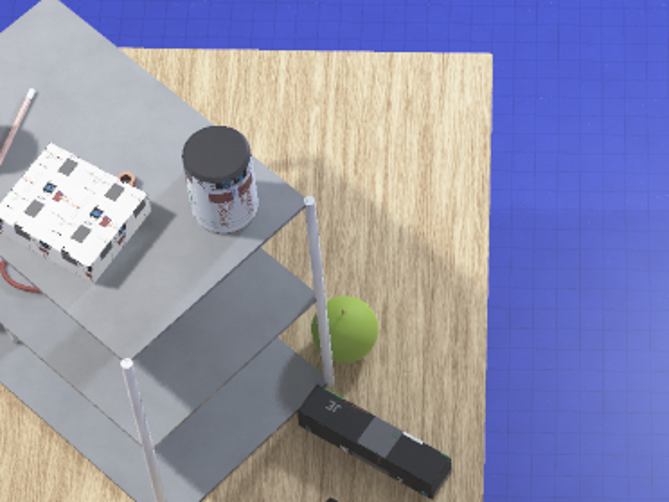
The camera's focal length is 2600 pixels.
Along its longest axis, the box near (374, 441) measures 0.2 m.
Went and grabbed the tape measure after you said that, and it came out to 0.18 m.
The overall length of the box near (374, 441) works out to 0.18 m.
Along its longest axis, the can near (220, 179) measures 0.11 m.
